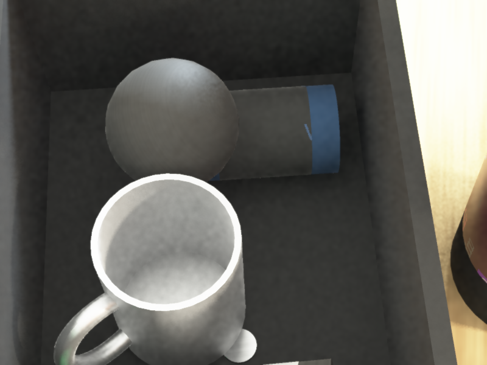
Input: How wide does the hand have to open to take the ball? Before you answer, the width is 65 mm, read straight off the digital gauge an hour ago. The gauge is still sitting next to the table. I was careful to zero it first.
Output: 65 mm
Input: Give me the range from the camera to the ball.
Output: It's 466 mm away.
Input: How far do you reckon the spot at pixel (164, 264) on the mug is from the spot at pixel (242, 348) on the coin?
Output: I get 63 mm.
